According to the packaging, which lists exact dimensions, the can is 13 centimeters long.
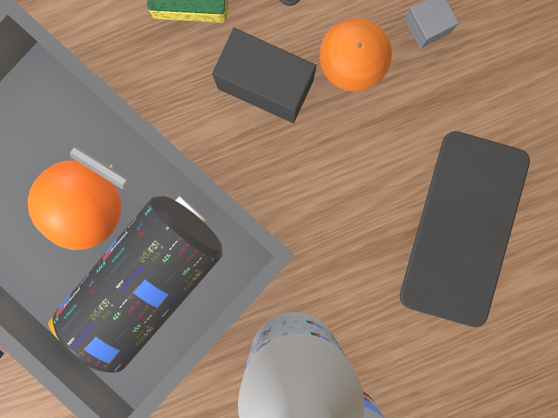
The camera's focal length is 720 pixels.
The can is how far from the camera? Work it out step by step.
Physical span ≈ 13.0 cm (given)
Opposite edges: (74, 357), (196, 216)
Span in the image = √((196 − 74)² + (357 − 216)²) = 186 px
Depth = focal length × physical span ÷ span in the image = 720 × 13.0 ÷ 186 = 50.3 cm
